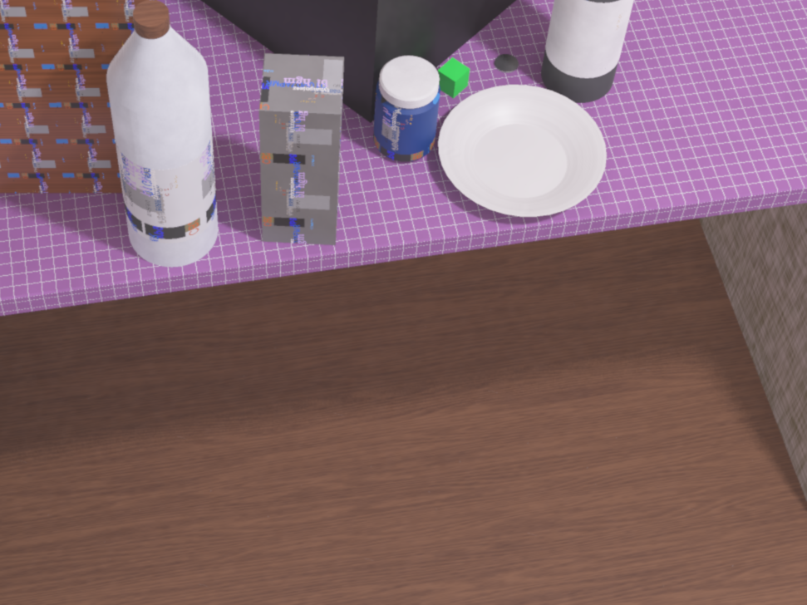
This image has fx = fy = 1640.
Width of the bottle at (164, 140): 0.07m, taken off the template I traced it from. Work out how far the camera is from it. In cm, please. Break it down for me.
Real size ≈ 7.0 cm, as given
Edges: (115, 137), (211, 129)
Apparent size = √((211 − 115)² + (137 − 129)²) = 96 px
Distance = focal length × real size / apparent size = 1640 × 7.0 / 96 = 119.6 cm
